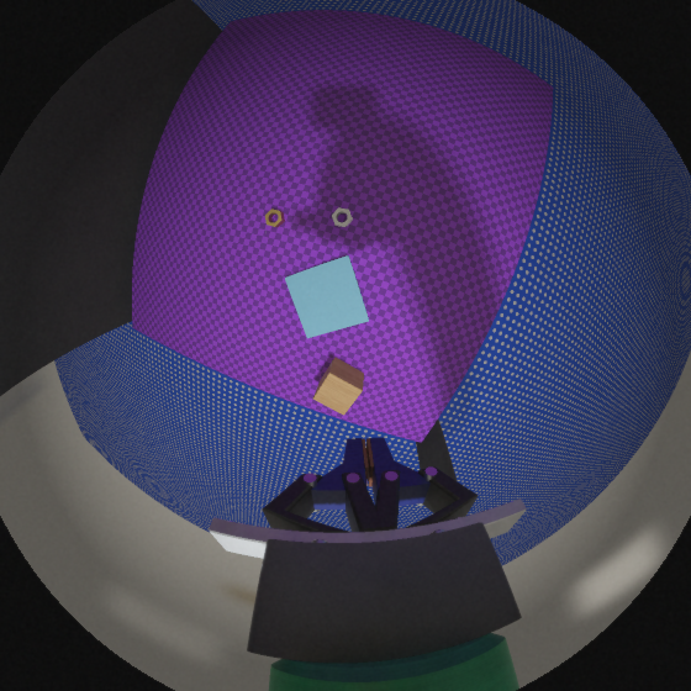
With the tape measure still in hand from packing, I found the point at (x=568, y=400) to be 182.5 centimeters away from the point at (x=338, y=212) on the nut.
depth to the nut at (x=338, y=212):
30.2 centimeters
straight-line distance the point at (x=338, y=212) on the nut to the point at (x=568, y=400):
182.5 centimeters
